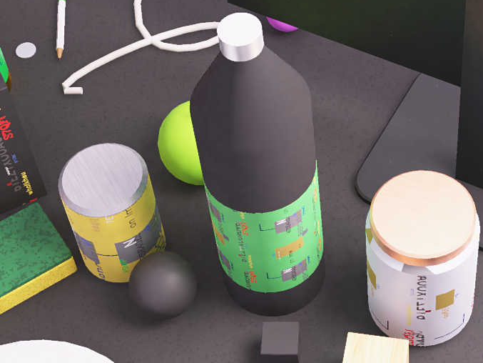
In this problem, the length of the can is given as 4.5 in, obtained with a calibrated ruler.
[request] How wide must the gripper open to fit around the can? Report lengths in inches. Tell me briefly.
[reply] 2.9 in wide.
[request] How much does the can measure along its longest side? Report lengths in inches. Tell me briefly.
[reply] 4.5 in.
